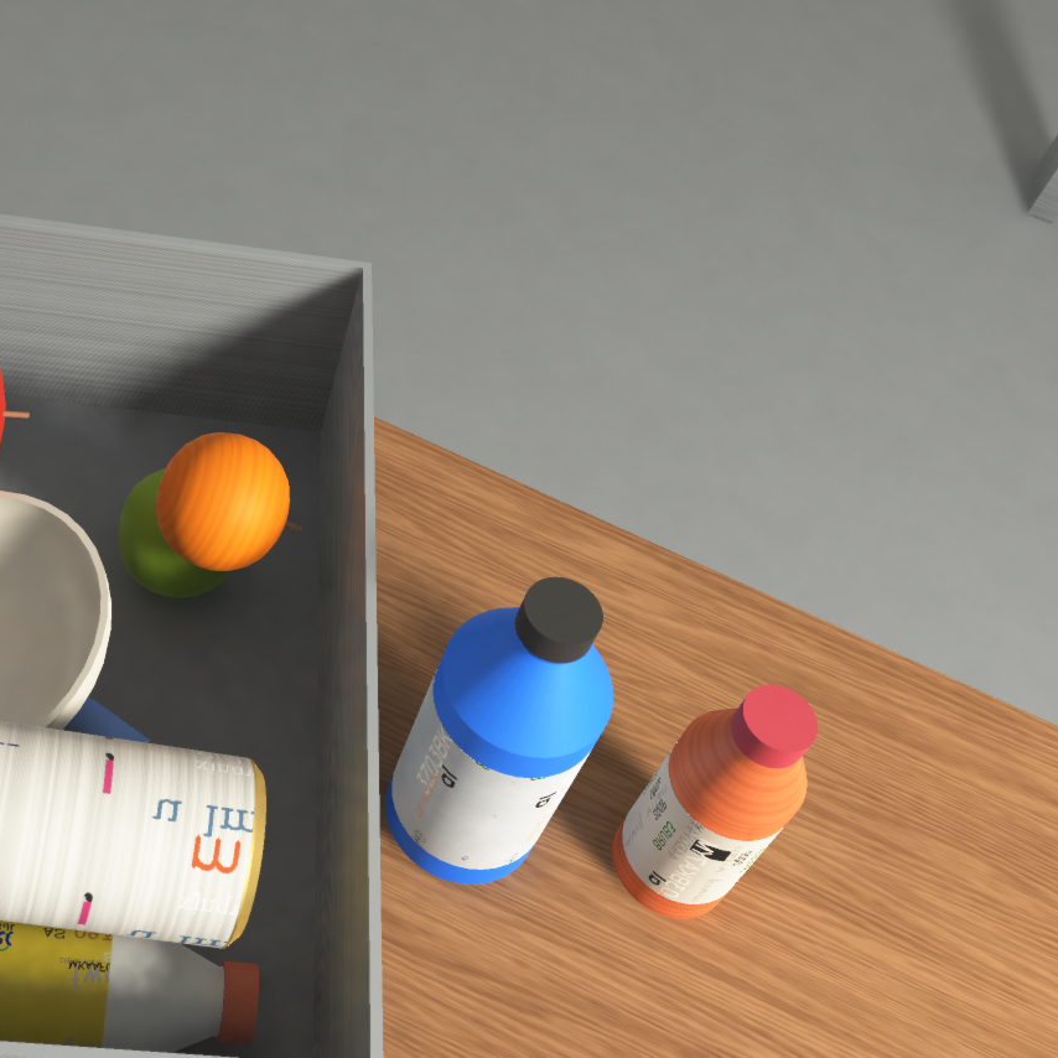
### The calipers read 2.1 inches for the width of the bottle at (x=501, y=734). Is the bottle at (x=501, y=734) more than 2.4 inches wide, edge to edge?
No.

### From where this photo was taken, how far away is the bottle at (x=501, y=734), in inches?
19.4 inches.

